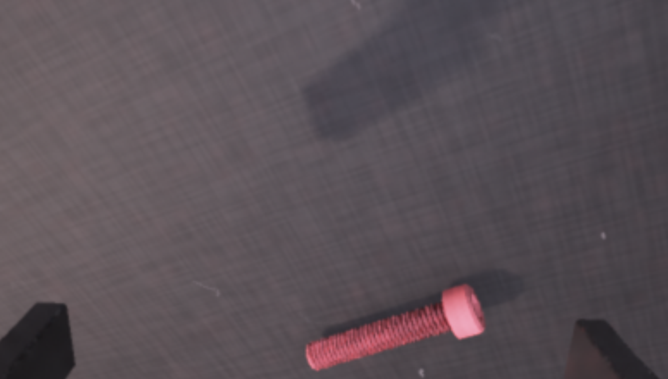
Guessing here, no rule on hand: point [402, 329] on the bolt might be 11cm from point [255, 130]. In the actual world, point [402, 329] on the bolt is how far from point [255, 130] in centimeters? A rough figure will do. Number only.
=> 8
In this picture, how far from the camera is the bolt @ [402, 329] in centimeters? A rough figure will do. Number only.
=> 18
